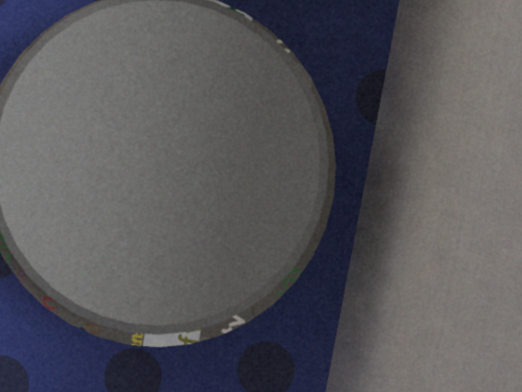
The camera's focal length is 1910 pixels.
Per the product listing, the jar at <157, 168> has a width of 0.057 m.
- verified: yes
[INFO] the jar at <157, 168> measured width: 0.057 m
